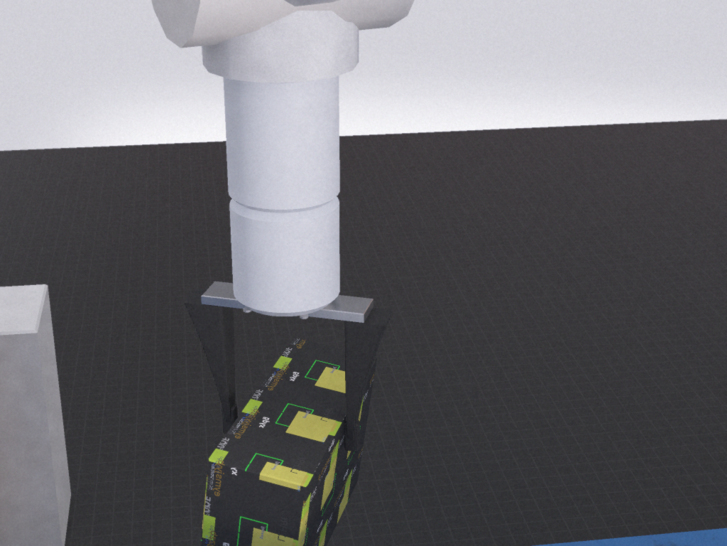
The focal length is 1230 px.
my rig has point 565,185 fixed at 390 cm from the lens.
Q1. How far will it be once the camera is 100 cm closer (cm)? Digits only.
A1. 290

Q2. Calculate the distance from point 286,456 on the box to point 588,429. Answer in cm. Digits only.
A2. 192.7

